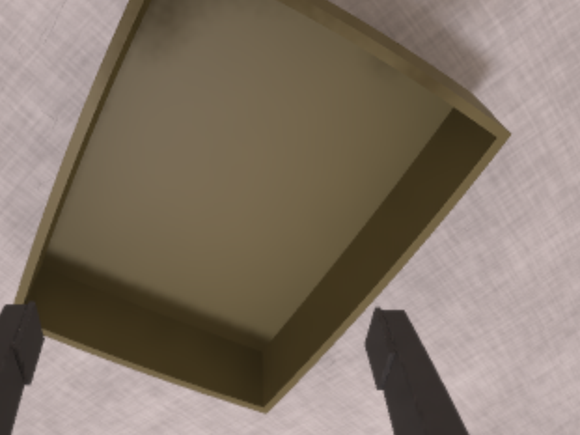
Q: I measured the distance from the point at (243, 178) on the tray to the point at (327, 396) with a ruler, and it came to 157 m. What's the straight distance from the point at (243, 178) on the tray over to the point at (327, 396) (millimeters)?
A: I think there's been a mix-up: it looks like 157 millimetres, not 157 m.
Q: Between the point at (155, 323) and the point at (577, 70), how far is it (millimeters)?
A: approx 227 millimetres
